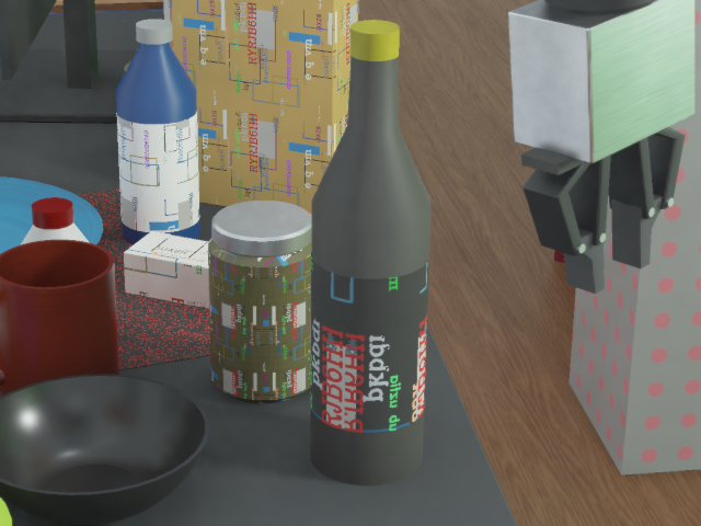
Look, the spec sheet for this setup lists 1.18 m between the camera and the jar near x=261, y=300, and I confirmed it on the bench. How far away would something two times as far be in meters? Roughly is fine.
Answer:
2.36 m
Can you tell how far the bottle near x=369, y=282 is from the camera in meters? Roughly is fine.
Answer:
about 1.06 m
